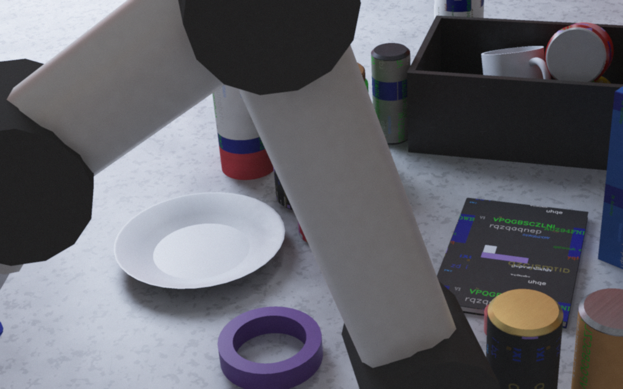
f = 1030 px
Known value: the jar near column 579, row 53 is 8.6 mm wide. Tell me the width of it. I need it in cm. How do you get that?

8.6 mm can't be right, so I'll go by the picture.
Depth ~ 133.3 cm
Edge pixels: (546, 49), (613, 54)
Apparent span = sqrt((613 - 546)**2 + (54 - 49)**2) = 67 px
Real span = depth * apparent span / focal length = 133.3 * 67 / 1030 = 8.7 cm
